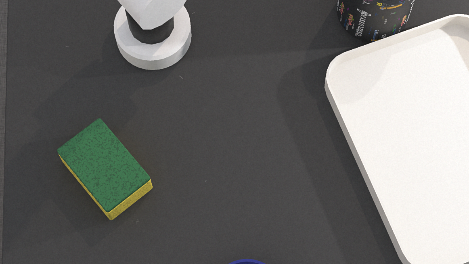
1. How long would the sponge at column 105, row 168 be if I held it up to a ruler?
Around 10 cm
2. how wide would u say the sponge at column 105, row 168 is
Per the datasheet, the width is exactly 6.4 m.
About 6.4 cm, going by the photo. Is 6.4 m a typo?
